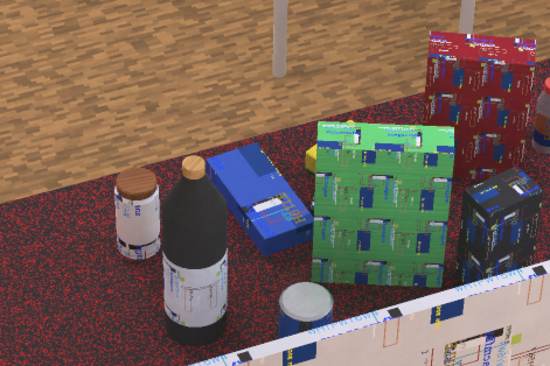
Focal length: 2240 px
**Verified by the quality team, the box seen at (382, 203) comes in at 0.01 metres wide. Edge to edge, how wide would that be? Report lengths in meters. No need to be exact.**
0.01 metres can't be right. It looks like about 0.2 metres.

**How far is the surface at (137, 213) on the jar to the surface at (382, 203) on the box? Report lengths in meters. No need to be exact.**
Around 0.4 metres.

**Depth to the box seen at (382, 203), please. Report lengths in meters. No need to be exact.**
About 3.1 metres.

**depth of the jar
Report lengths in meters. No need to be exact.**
I'd estimate 3.2 metres.

